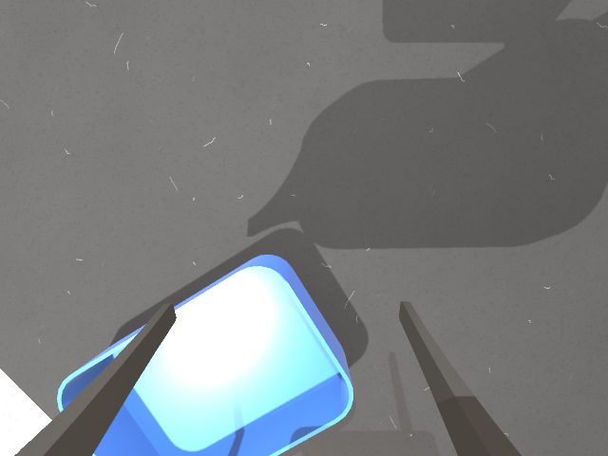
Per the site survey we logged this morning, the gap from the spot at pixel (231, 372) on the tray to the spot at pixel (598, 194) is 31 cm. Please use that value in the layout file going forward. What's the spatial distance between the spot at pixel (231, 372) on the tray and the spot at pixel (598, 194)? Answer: 31 cm
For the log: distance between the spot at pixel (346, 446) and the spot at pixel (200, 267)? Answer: about 18.9 cm
